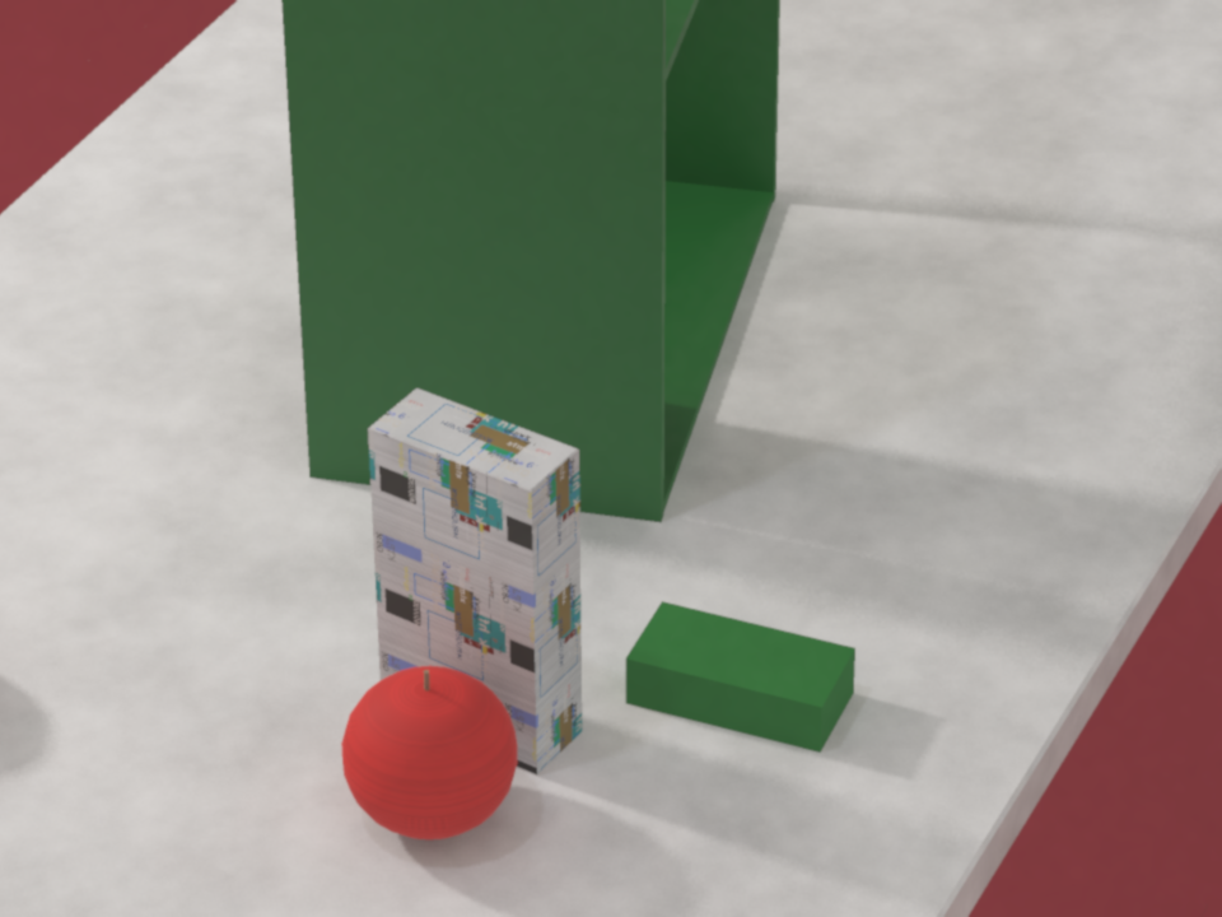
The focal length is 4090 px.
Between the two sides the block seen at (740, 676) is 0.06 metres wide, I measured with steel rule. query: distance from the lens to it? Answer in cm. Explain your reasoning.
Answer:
Real size = 6.0 cm, as given
Opposite edges: (726, 727), (752, 622)
Apparent size = √((752 - 726)² + (727 - 622)²) = 108 px
Depth = focal length · real size / apparent size = 4090 · 6.0 / 108 = 227.2 cm
